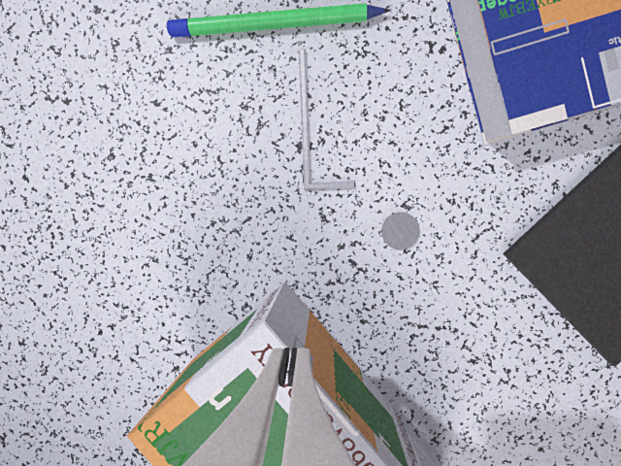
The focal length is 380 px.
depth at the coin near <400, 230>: 9.3 inches
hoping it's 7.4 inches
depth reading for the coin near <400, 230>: 9.3 inches
